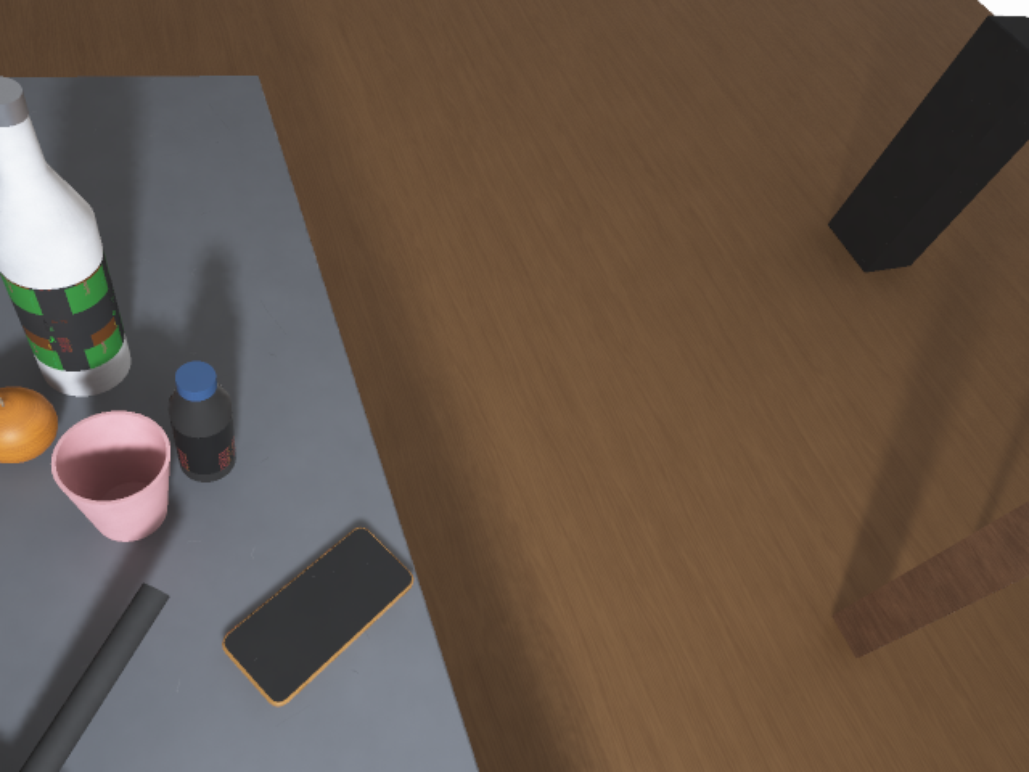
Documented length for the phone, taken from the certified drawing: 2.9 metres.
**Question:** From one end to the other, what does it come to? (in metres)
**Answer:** About 0.151 metres, going by the photo. Is 2.9 metres a typo?

